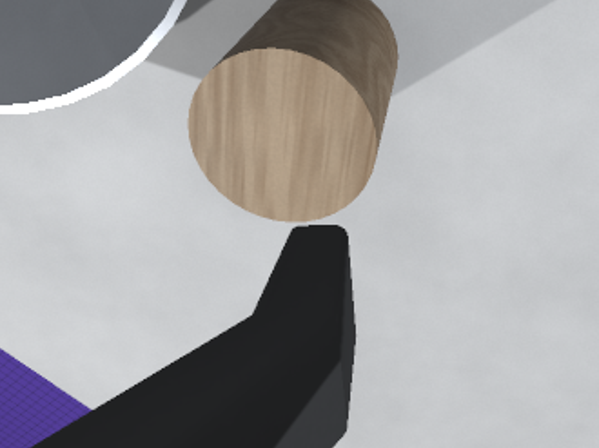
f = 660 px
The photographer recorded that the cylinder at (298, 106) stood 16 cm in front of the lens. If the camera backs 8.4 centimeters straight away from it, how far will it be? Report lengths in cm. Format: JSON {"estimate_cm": 24.4}
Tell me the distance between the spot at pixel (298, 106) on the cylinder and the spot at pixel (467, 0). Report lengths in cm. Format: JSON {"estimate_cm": 8}
